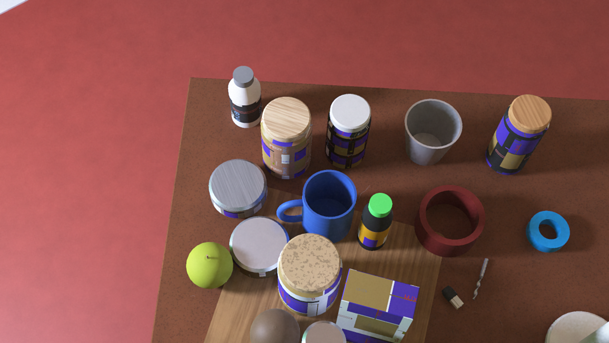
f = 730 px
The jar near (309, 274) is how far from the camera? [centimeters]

92.1 centimetres

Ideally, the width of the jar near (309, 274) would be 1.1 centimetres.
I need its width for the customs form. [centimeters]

8.2 centimetres

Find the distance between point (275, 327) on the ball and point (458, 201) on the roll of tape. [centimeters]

33.8 centimetres

